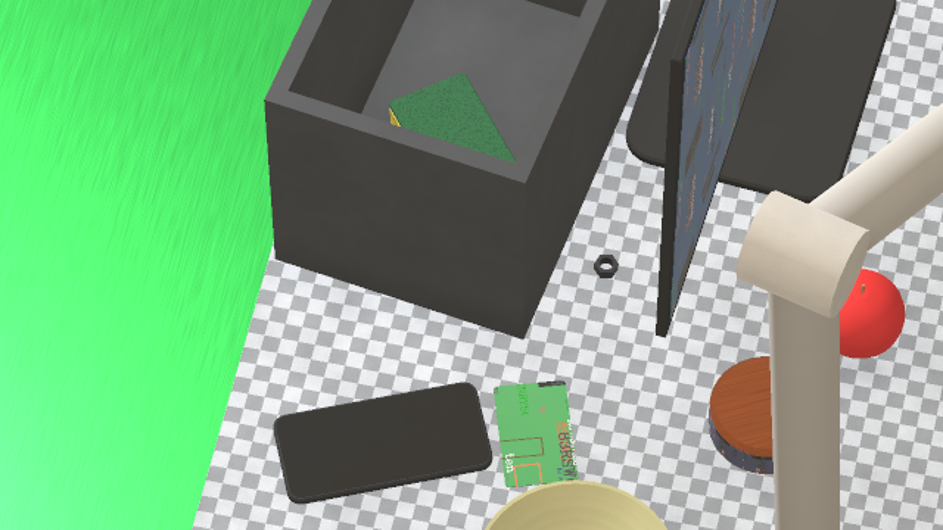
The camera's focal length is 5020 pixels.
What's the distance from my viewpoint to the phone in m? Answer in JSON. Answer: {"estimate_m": 3.7}
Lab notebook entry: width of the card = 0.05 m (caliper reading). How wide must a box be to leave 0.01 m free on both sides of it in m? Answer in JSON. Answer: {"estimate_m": 0.07}
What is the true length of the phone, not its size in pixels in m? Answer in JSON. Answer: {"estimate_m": 0.15}
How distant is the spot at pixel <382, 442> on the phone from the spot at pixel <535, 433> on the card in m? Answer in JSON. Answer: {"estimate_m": 0.11}
